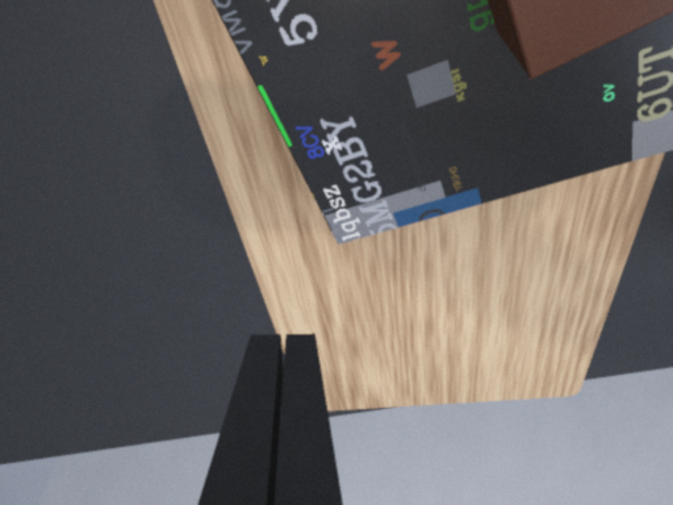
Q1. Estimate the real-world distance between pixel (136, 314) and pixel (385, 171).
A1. 194 millimetres

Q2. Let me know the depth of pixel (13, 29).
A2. 182 millimetres

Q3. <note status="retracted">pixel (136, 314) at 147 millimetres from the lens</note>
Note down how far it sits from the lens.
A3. 294 millimetres

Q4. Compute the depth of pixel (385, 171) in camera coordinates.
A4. 182 millimetres

